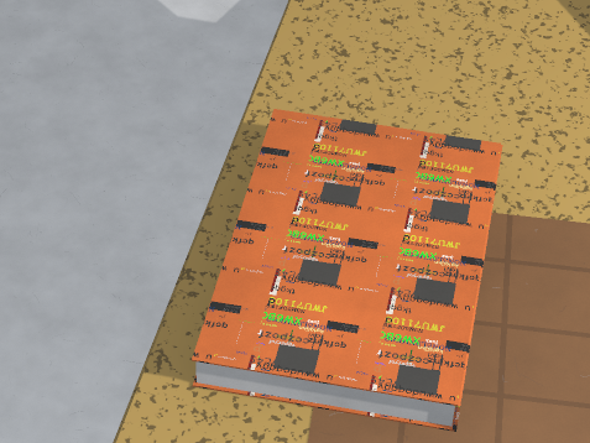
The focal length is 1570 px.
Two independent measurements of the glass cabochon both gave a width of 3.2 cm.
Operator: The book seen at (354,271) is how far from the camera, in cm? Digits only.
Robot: 78.3
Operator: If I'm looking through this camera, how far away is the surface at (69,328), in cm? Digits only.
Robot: 164.2
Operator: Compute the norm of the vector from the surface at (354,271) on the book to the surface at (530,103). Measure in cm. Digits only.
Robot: 19.2
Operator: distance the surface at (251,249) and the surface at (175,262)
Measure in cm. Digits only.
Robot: 92.8
